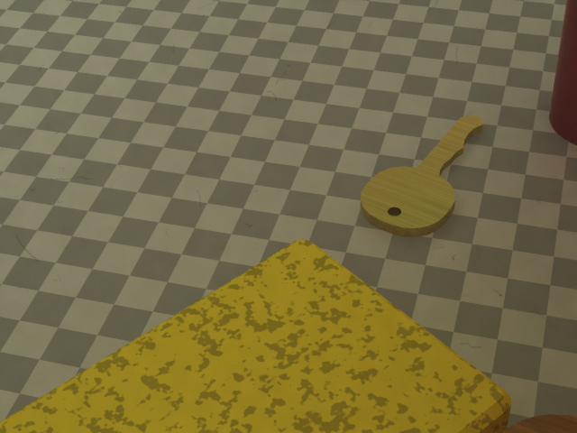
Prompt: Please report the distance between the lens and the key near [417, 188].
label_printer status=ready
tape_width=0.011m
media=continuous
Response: Close to 0.312m.

